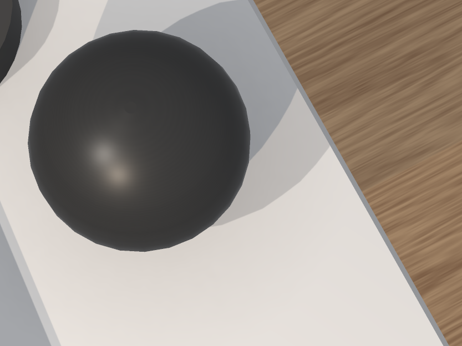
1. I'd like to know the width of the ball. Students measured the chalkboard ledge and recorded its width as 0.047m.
~0.065m
